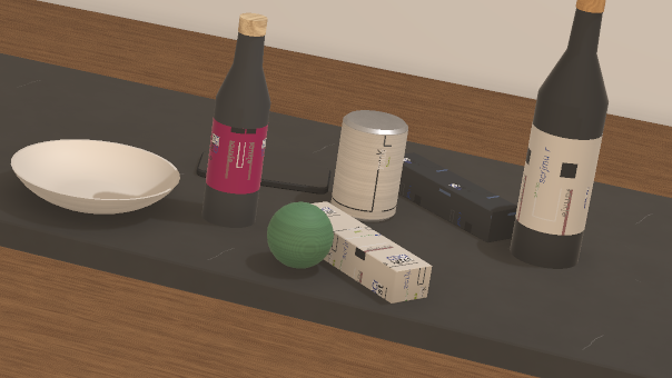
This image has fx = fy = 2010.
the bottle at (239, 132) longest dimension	0.24 metres.
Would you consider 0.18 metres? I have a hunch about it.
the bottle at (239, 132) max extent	0.24 metres.
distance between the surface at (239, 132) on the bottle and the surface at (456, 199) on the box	0.28 metres.
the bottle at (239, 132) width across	0.06 metres.
